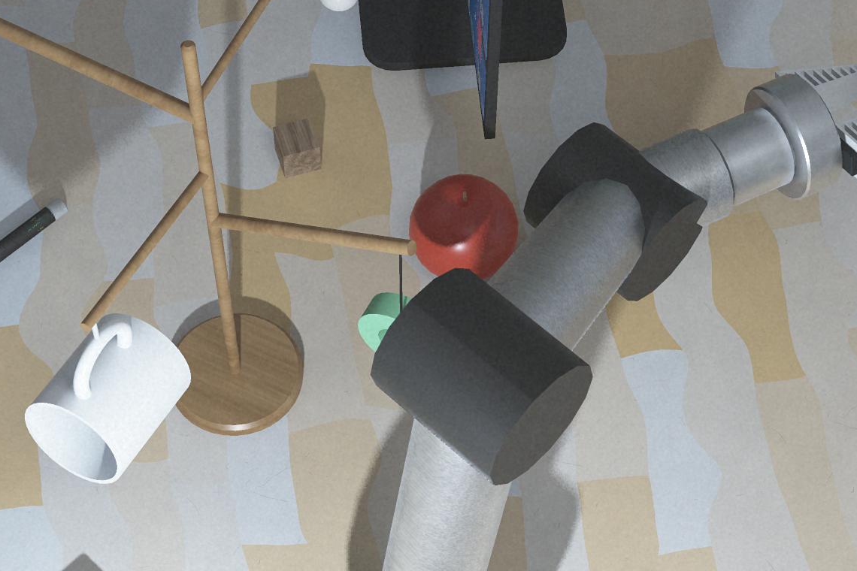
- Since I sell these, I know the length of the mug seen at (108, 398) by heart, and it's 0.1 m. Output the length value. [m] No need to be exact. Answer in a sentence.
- The longest visible dimension of the mug seen at (108, 398) is 0.1 m.
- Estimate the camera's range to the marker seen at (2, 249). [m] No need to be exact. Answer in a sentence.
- The marker seen at (2, 249) is at a depth of 1.5 m.
